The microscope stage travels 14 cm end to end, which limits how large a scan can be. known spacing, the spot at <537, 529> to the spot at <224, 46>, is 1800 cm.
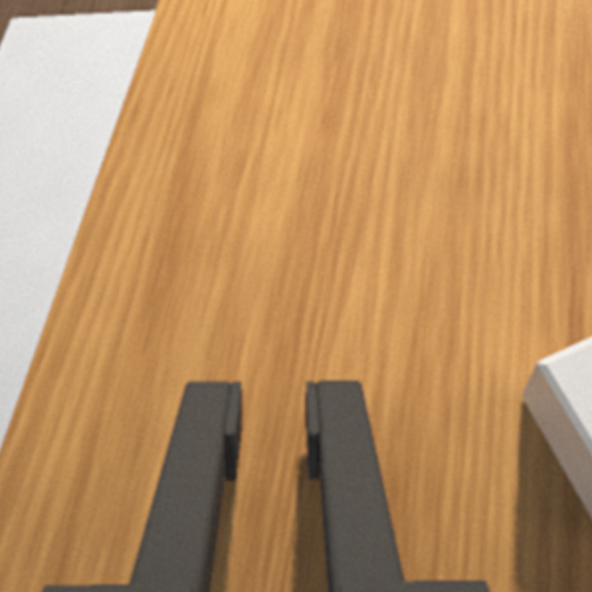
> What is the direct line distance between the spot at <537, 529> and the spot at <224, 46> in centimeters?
It looks closer to 16.7 cm, so I'd double-check that 1800 cm.
